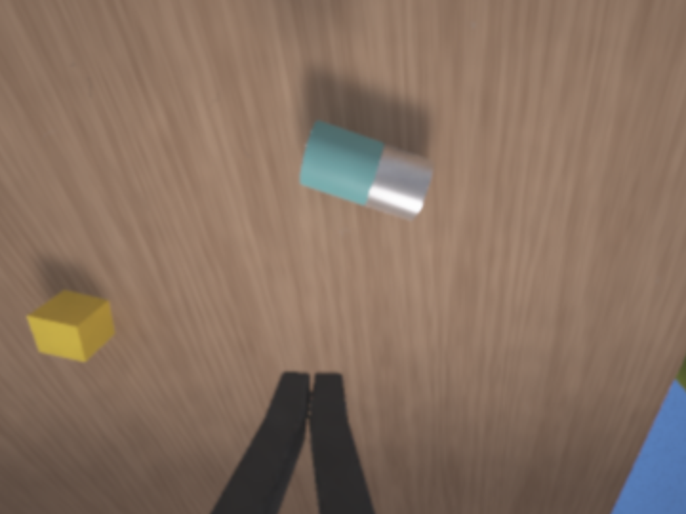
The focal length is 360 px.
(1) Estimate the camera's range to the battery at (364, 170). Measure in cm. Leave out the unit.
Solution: 14.5
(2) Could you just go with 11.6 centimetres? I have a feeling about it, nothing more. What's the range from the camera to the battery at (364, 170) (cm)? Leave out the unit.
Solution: 14.5
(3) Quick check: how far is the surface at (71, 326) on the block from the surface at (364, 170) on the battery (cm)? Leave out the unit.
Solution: 18
